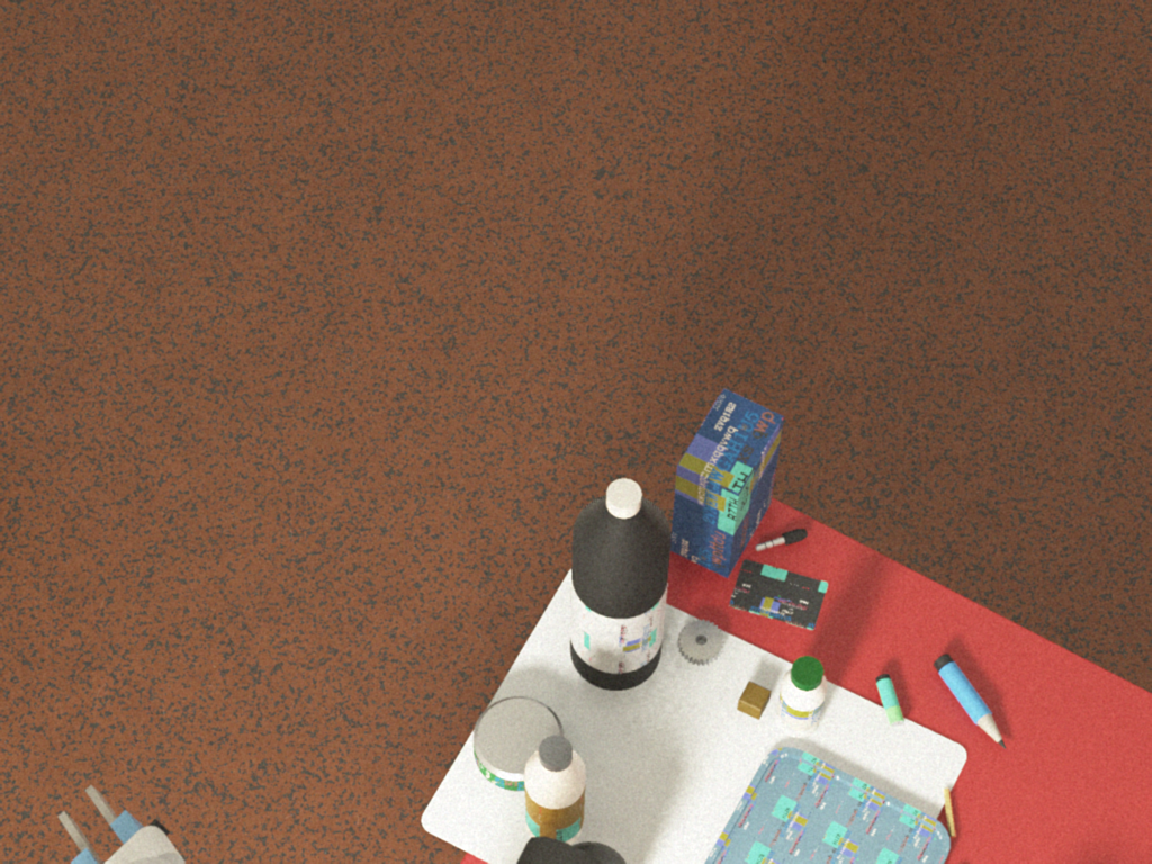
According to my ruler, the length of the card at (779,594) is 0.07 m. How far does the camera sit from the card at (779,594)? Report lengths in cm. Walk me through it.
Real span = 7.0 cm, as given
Endpoints: (736, 582), (820, 606)
Span in pixels = √((820 - 736)² + (606 - 582)²) = 87 px
Focal length ≈ 2800 px
Depth = focal length × real span / span in pixels = 2800 × 7.0 / 87 = 225.3 cm
